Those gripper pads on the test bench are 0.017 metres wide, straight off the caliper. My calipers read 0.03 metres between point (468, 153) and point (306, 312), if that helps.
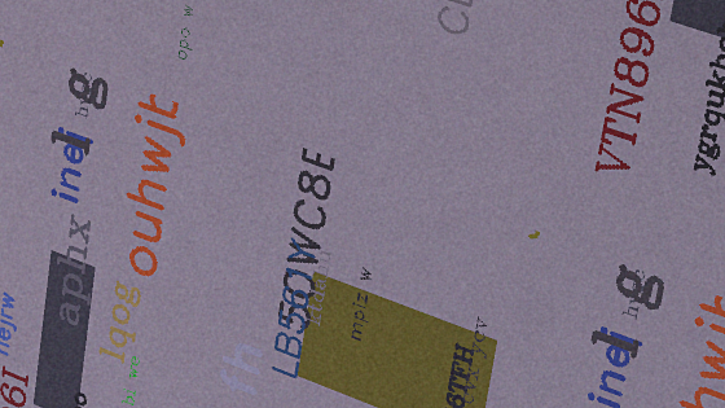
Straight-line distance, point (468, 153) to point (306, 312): 0.03 metres.
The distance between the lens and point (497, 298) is 0.33 metres.
